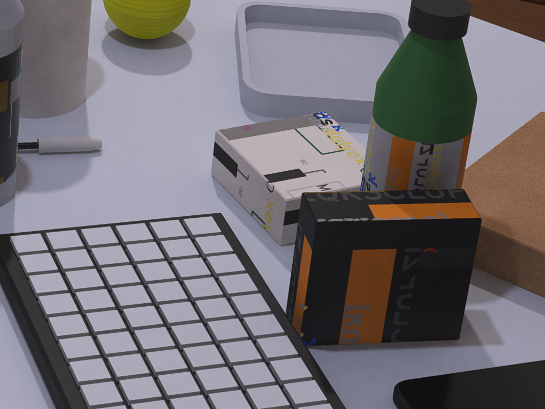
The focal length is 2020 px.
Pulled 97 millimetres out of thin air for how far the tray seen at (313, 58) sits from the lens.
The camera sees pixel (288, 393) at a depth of 955 millimetres.
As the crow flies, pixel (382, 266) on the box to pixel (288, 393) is 89 millimetres.
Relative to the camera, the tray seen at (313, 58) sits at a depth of 1293 millimetres.
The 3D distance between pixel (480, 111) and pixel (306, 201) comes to 293 millimetres.
